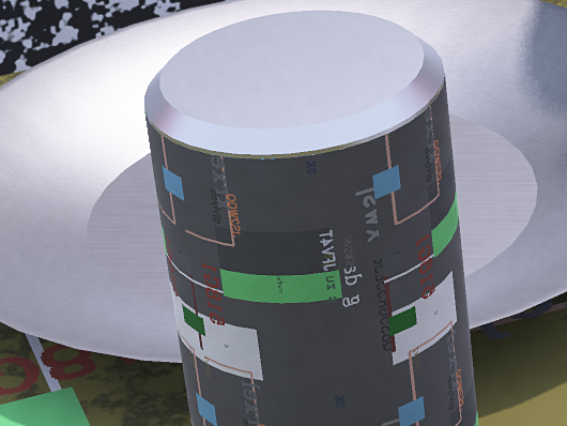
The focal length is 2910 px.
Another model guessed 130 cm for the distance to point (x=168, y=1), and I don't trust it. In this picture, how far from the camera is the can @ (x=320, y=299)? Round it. roughly 62 cm
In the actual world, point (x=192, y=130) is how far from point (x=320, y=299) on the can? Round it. roughly 5 cm
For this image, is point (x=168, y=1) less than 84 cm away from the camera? nope
